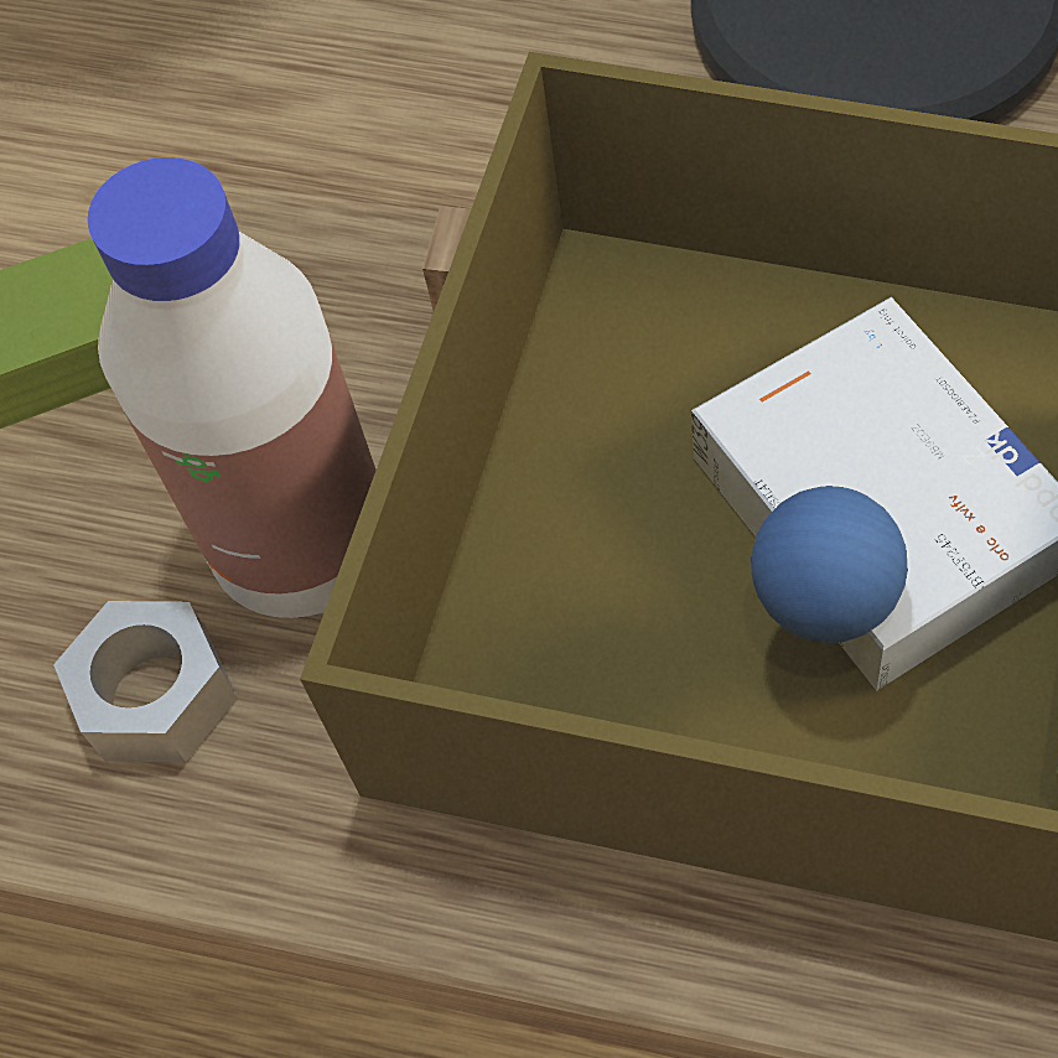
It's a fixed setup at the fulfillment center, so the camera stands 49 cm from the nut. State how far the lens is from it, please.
49 cm
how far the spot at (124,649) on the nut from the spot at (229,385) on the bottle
roughly 11.3 cm
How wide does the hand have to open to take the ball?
roughly 3.9 cm
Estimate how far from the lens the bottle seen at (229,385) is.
roughly 41.3 cm
